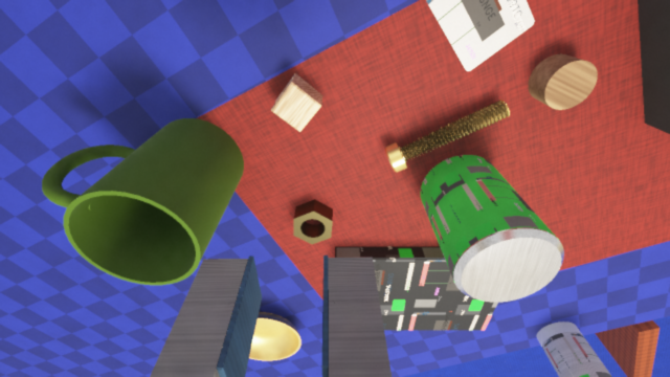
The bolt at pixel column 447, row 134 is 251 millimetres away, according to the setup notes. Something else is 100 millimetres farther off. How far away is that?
That would be 351 millimetres.

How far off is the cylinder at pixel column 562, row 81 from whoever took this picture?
It's 221 millimetres away.

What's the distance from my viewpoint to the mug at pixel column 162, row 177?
The camera is 189 millimetres from the mug at pixel column 162, row 177.

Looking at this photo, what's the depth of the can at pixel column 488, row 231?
198 millimetres.

